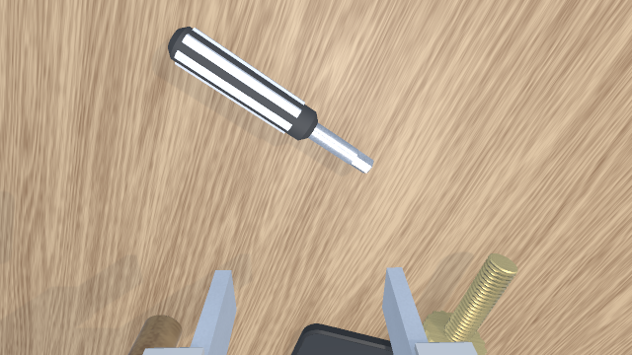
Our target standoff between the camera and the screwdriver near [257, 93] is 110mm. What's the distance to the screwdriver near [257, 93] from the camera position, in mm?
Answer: 154mm
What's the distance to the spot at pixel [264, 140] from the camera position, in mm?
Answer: 182mm
